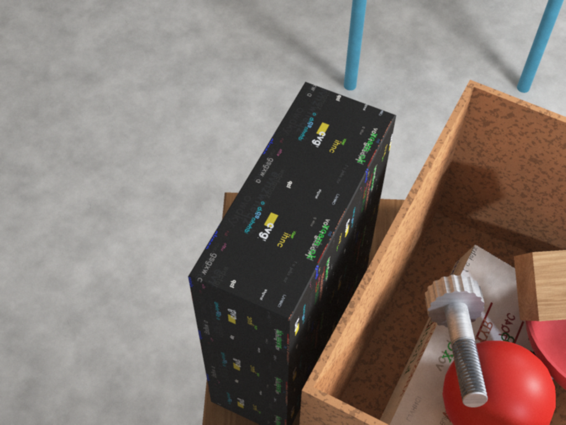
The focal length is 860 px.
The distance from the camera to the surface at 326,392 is 0.56 m.
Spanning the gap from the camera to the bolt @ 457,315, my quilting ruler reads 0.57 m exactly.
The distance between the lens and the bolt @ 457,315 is 0.57 m.
